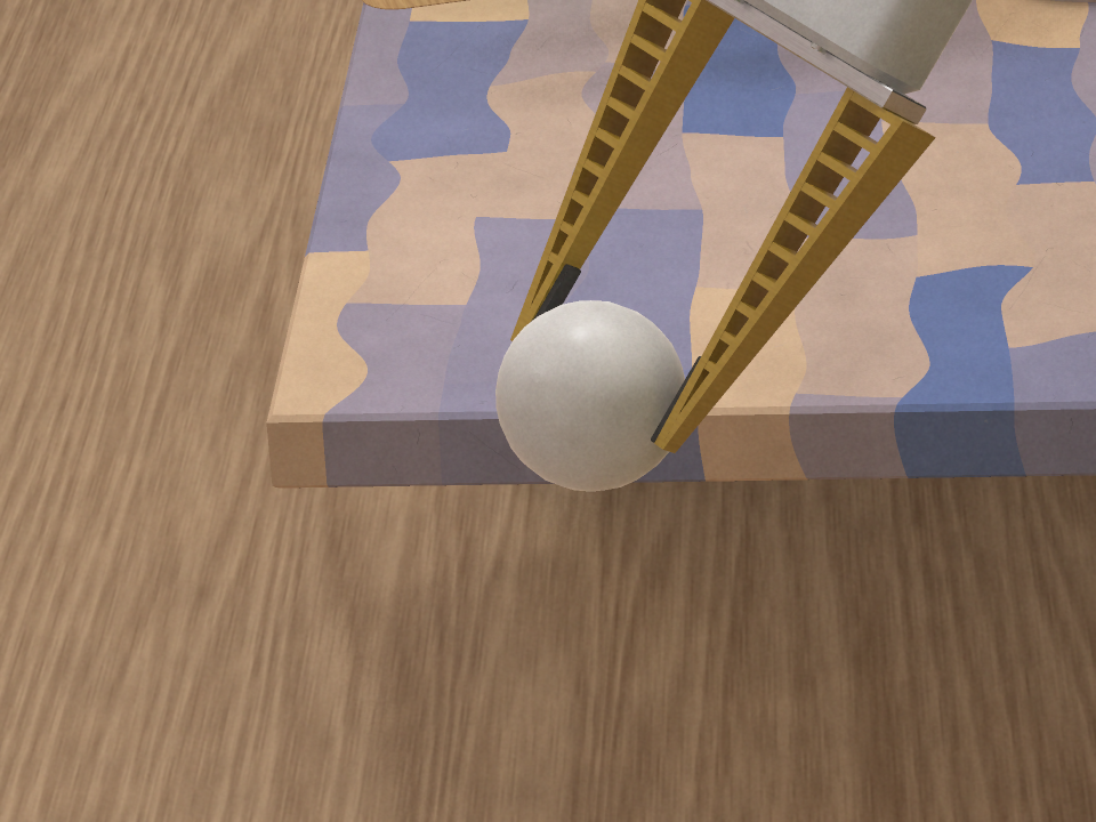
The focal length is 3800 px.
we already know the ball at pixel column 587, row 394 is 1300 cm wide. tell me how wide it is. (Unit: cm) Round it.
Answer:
That 1300 cm doesn't fit this picture. I'd estimate 5 cm.
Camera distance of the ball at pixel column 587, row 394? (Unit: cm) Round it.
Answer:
110 cm
